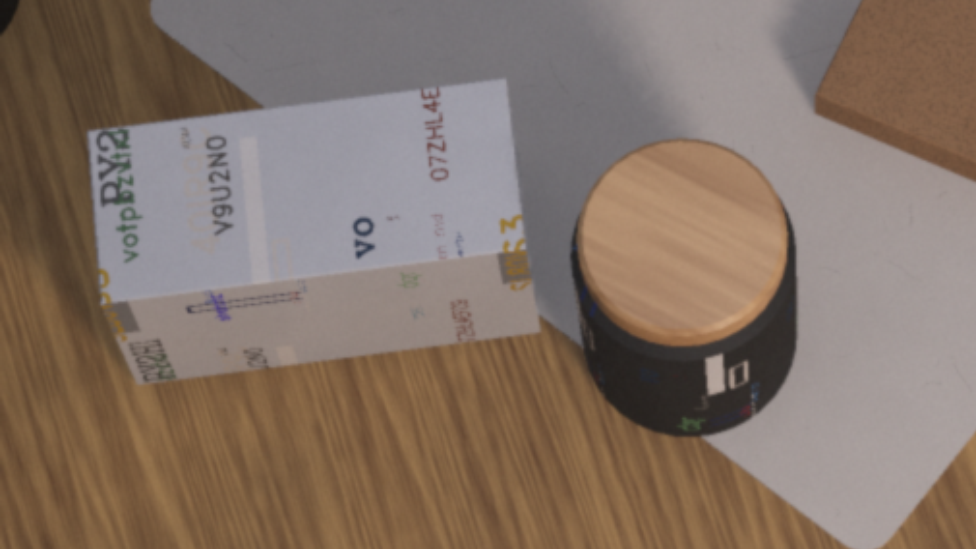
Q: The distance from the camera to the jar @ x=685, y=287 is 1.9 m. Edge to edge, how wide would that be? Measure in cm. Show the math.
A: Distance = 190.0 cm (given)
Endpoints: (575, 290), (795, 285)
Size in pixels = √((795 - 575)² + (290 - 285)²) = 220 px
Focal length ≈ 4400 px
Real size = distance · size in pixels / focal length = 190.0 · 220 / 4400 = 9.5 cm
